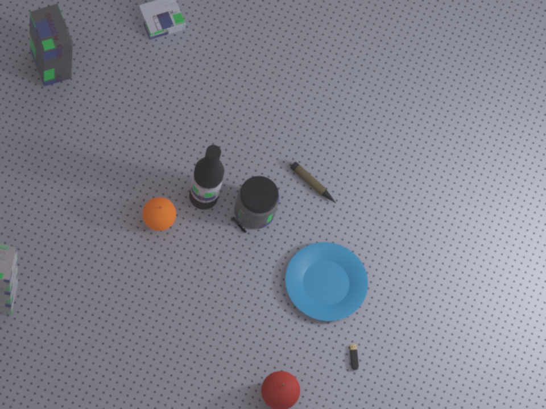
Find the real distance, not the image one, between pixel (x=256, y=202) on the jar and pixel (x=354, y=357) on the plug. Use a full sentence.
Pixel (x=256, y=202) on the jar and pixel (x=354, y=357) on the plug are 0.37 m apart.
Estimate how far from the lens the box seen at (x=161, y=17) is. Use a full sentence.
The box seen at (x=161, y=17) is at a depth of 3.78 m.
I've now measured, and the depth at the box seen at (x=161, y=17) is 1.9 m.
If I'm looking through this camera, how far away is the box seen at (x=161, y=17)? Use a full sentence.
The depth at the box seen at (x=161, y=17) is 1.9 m.
